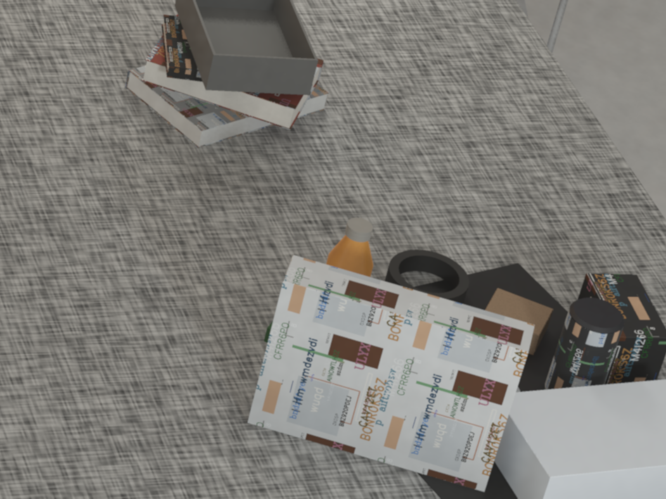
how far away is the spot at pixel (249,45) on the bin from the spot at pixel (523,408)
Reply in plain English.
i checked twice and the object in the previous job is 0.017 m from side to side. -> Estimated: 0.75 m.
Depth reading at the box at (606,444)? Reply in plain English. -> 3.23 m, roughly.
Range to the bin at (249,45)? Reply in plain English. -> Somewhere near 3.76 m.
